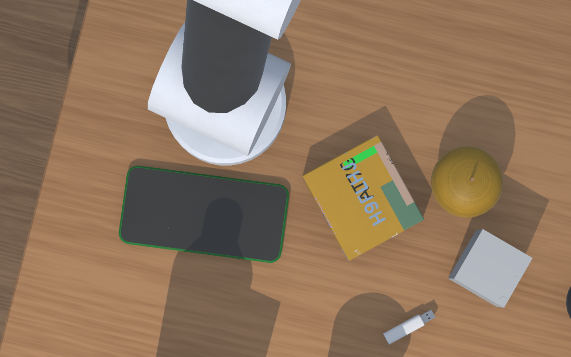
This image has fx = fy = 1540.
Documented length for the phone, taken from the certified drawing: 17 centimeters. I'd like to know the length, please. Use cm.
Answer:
17 cm
